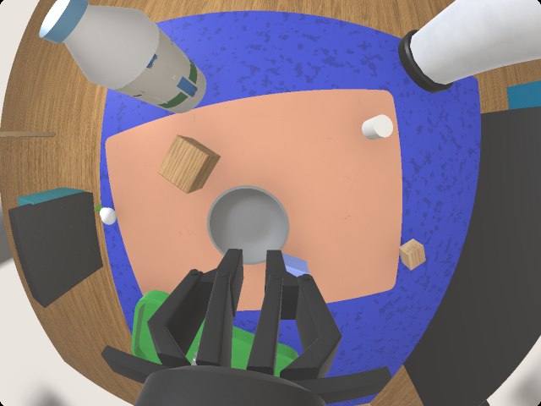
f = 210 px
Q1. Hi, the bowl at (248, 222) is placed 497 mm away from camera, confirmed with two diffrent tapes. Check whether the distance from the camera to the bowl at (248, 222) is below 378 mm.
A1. no

